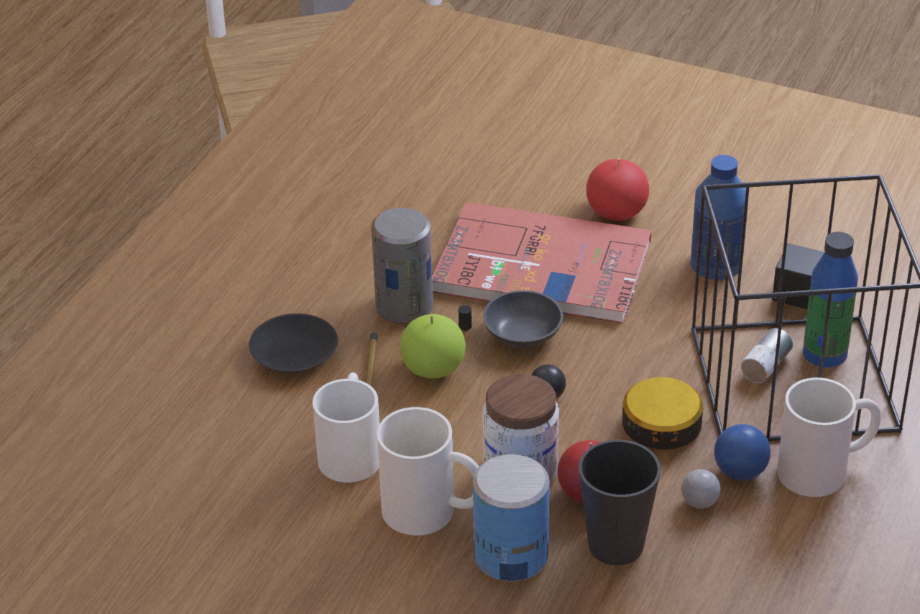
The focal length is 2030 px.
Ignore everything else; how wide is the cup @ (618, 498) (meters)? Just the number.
0.07
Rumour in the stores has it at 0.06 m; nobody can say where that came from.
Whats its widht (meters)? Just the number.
0.07
